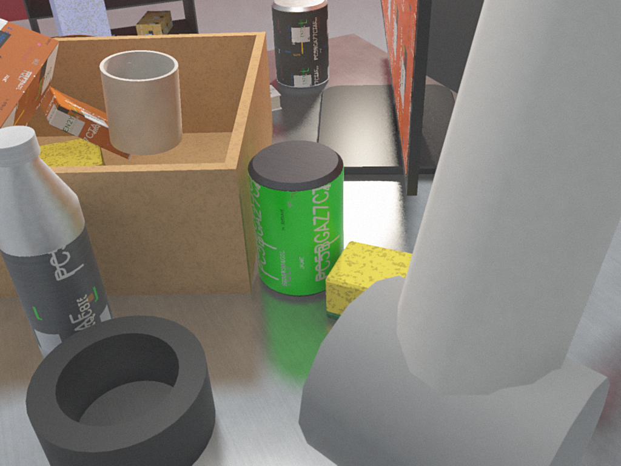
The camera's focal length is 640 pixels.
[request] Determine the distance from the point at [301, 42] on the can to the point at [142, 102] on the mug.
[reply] Approximately 30.7 cm
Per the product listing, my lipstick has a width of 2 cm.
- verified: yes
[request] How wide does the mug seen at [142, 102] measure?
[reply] Approximately 7 cm
